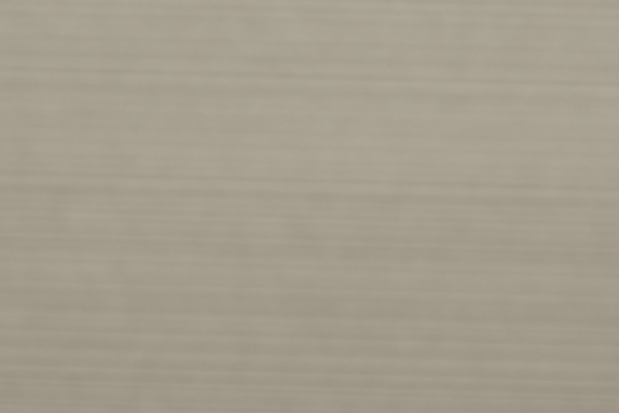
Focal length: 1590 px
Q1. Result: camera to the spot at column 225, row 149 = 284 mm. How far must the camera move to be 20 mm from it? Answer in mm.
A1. 264

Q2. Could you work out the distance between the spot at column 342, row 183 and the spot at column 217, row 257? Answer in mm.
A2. 33

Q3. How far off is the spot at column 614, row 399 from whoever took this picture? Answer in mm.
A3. 346

